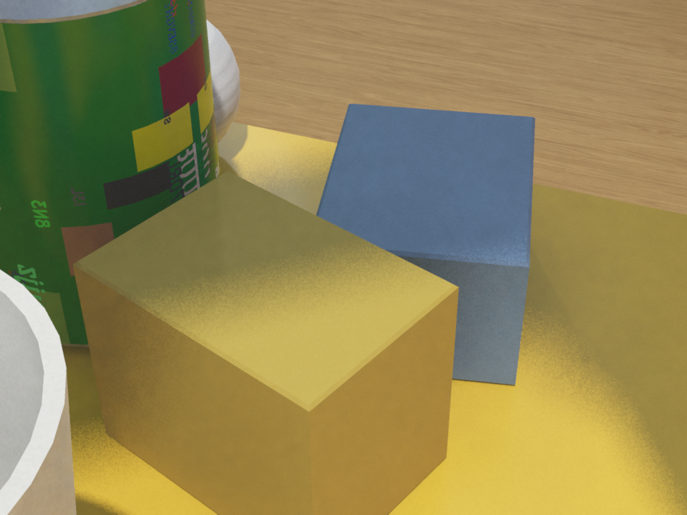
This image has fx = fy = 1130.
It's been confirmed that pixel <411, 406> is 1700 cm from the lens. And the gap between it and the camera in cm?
That 1700 cm doesn't fit this picture. I'd estimate 26 cm.

